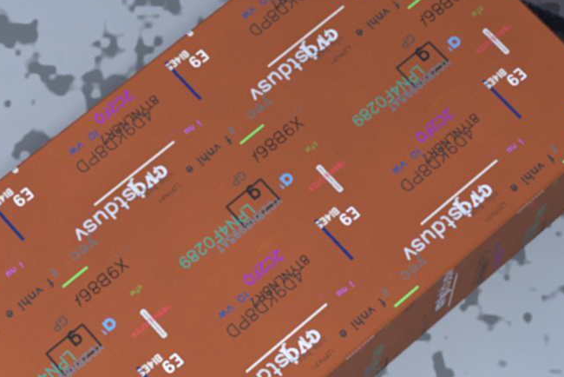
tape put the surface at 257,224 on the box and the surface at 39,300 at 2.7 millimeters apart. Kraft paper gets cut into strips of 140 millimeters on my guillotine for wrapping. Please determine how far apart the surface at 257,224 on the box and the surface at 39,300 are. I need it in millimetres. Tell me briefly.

I think there's been a mix-up: it looks like 62 millimeters, not 2.7 millimeters.

